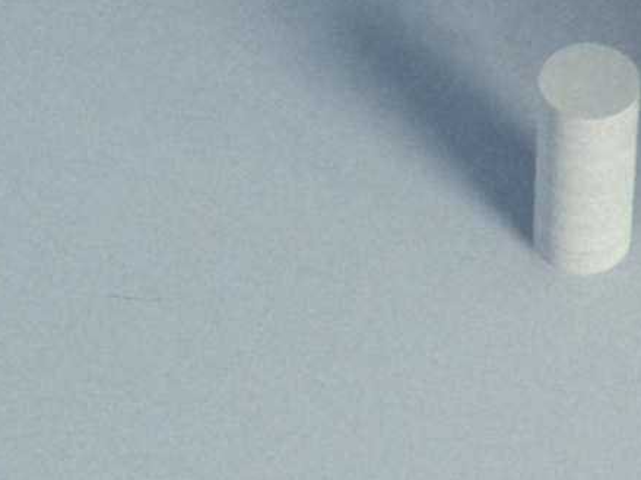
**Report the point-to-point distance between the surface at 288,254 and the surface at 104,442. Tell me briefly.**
6.6 cm or so.

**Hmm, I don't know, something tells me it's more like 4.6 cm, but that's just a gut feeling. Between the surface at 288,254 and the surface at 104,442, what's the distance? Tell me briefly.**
I'd say 6.6 cm.

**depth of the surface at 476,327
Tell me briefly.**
Approximately 90.2 cm.

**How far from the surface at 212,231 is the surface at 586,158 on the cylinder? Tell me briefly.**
Approximately 9.5 cm.

